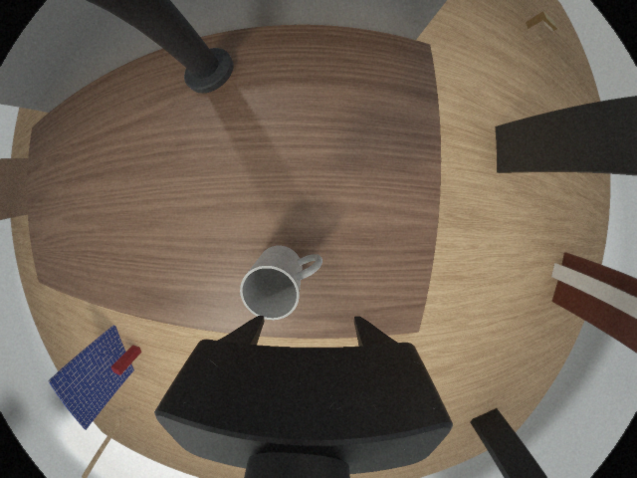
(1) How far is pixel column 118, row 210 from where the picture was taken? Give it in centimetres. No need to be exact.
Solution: 33 centimeters.
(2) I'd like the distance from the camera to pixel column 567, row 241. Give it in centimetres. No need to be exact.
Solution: 125 centimeters.
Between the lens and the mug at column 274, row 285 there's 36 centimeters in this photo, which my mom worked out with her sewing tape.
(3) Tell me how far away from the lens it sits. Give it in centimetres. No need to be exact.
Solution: 36 centimeters.
